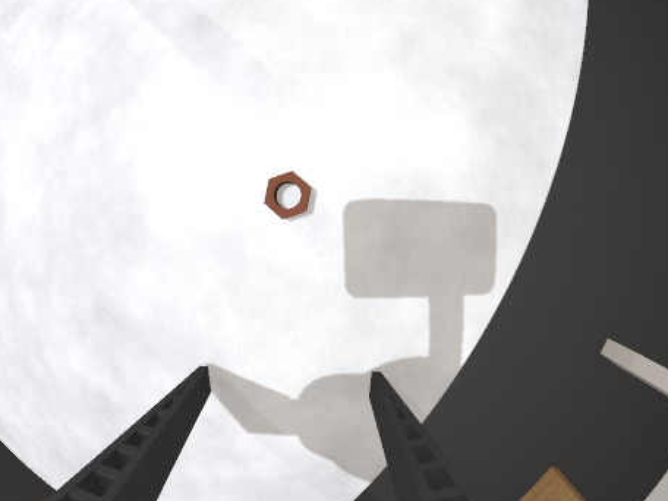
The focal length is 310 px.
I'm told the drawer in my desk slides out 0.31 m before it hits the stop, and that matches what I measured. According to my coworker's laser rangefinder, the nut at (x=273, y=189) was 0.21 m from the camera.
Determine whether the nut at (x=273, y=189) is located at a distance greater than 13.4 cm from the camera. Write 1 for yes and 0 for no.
1

